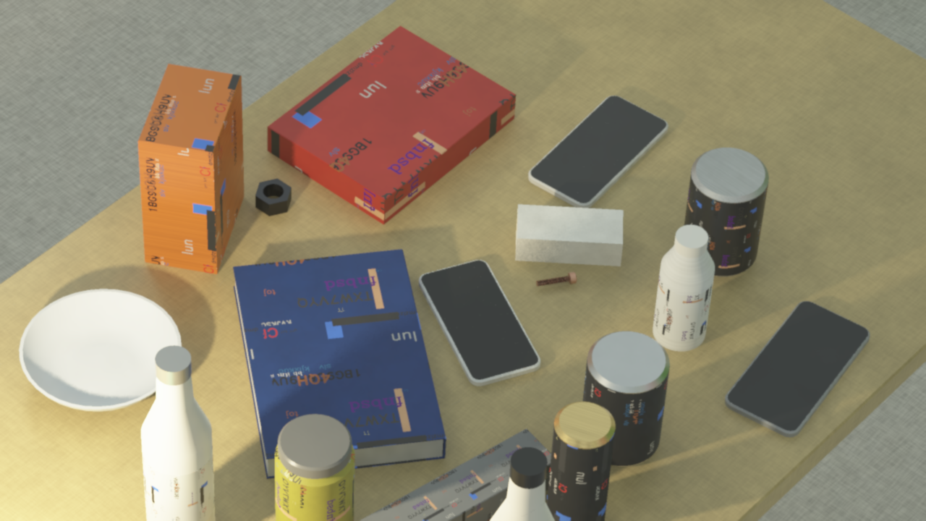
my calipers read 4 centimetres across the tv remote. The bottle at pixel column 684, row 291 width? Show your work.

Depth ≈ 275.3 cm
Endpoints: (658, 284), (711, 291)
Size in the image = √((711 − 658)² + (291 − 284)²) = 53 px
Focal length ≈ 2970 px
Physical size = depth × size in the image ÷ focal length = 275.3 × 53 ÷ 2970 = 4.9 cm
